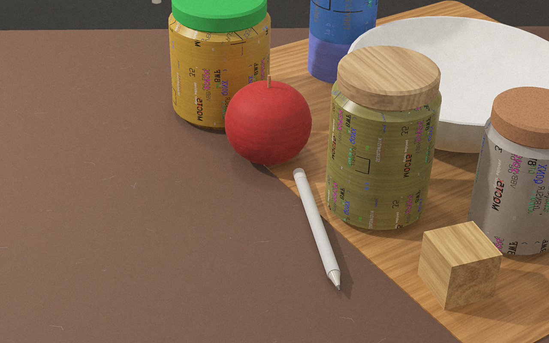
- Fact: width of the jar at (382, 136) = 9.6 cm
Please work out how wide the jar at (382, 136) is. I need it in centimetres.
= 9.6
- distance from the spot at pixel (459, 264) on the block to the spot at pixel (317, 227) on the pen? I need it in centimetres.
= 14.7
